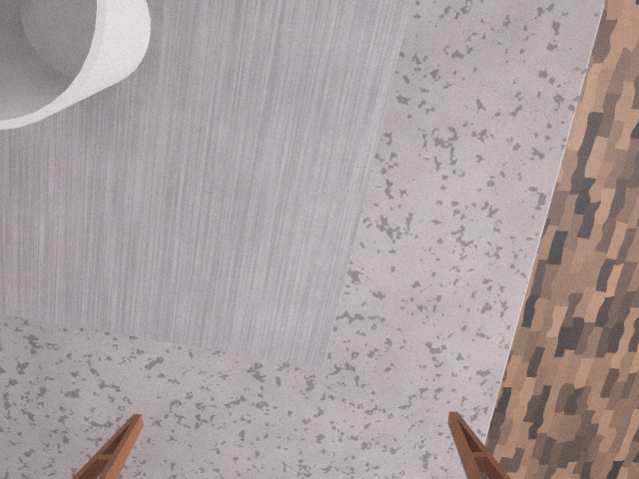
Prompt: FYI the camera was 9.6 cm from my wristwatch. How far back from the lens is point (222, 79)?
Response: 23.8 cm

